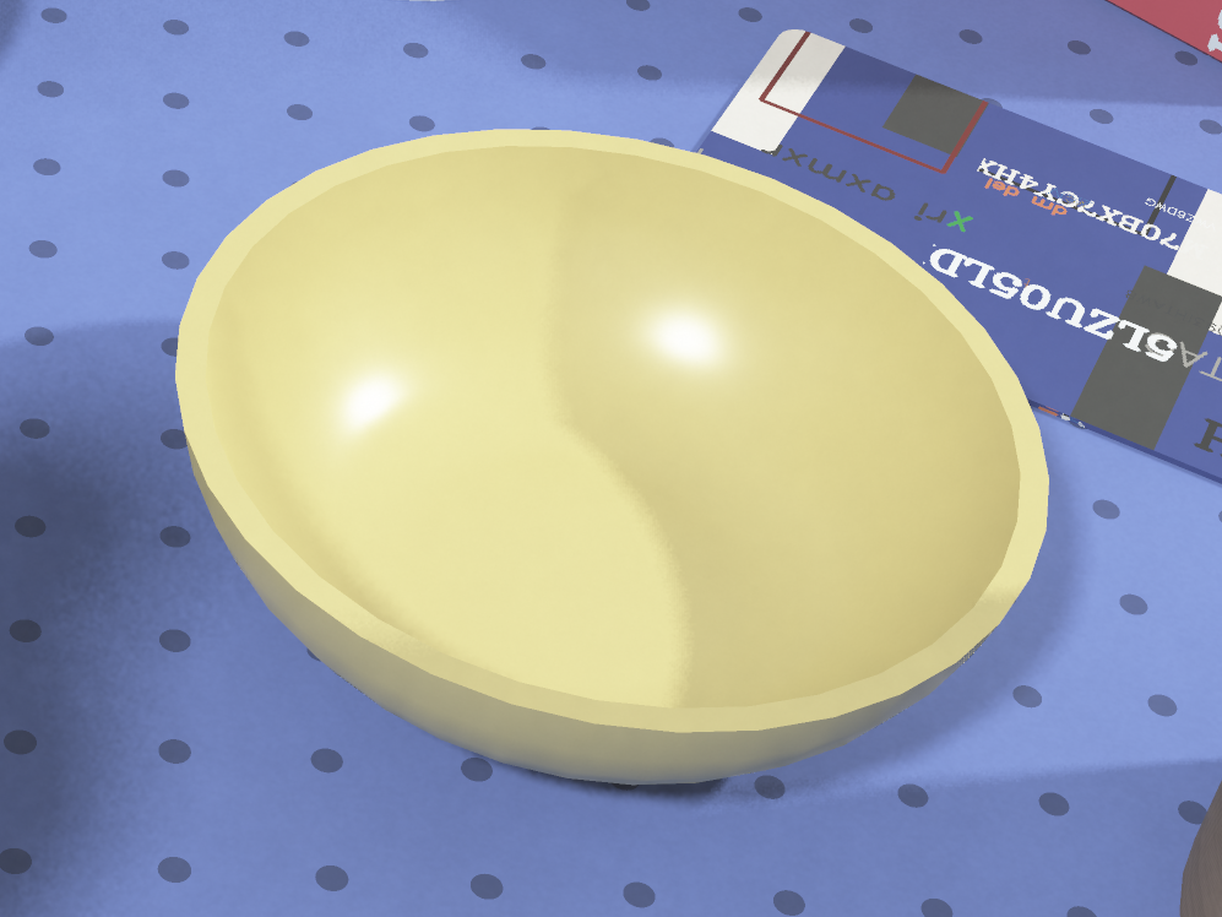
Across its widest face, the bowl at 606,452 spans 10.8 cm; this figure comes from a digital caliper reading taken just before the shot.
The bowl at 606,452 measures 10.8 cm across.
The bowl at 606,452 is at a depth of 46.1 cm.
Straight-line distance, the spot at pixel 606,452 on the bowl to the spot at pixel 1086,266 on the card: 9.7 cm.
